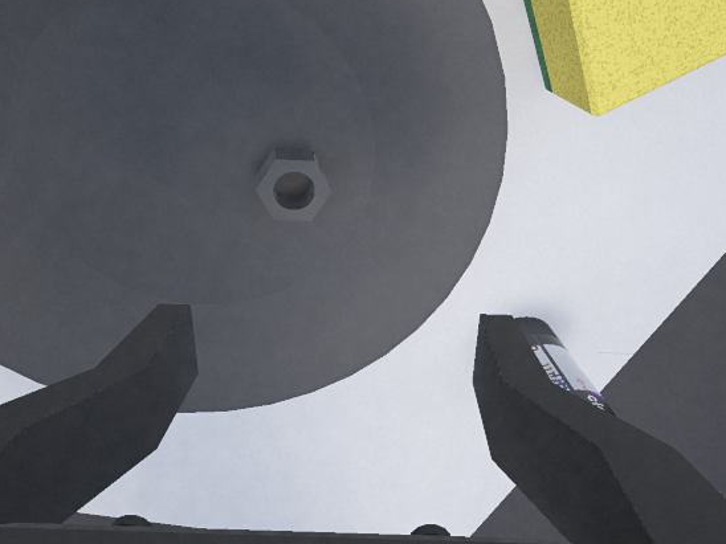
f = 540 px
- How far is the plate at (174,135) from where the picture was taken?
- 8.2 inches.
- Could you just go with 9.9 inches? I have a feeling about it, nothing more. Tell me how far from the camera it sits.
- 8.2 inches.
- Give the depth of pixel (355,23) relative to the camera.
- 7.6 inches.
